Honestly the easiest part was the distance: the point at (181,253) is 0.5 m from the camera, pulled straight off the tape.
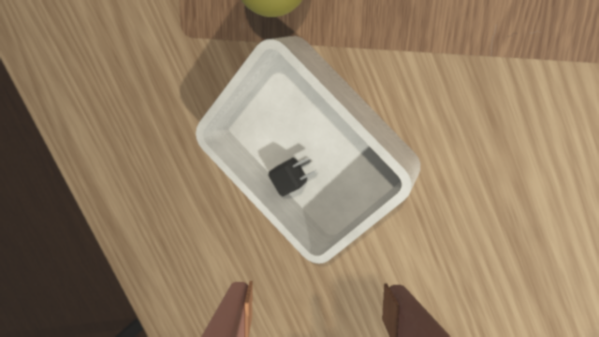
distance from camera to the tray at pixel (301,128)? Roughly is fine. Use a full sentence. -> The z-distance from the camera to the tray at pixel (301,128) is 0.39 m.
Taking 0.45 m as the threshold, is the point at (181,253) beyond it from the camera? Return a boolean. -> true
